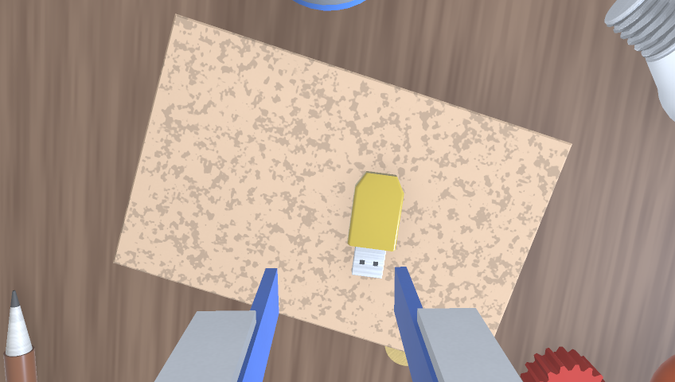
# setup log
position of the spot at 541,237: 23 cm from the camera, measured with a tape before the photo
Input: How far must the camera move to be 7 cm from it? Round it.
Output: Going by the figure you gave, it's 16 cm.
